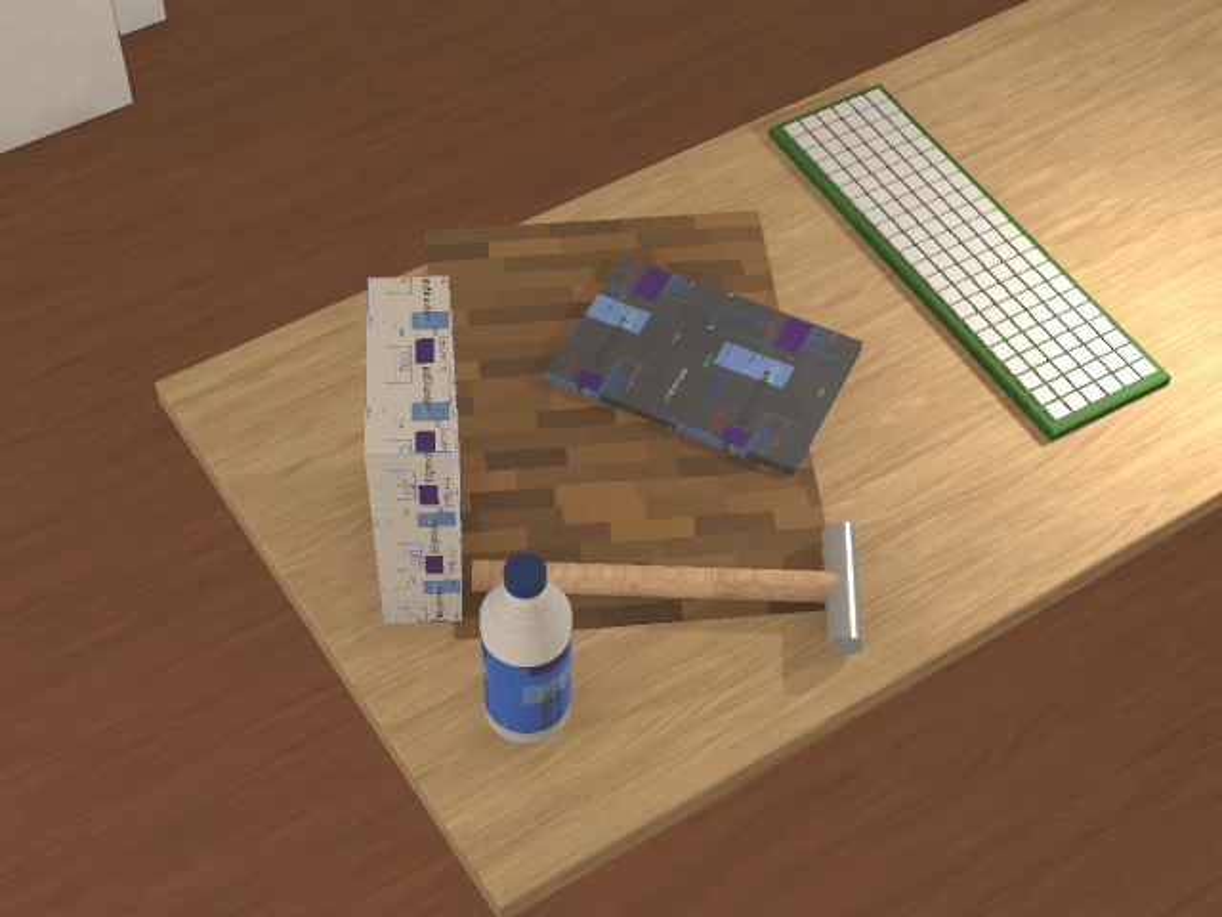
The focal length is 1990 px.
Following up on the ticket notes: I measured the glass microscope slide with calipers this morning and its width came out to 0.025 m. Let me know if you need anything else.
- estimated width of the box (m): 0.06
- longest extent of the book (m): 0.23
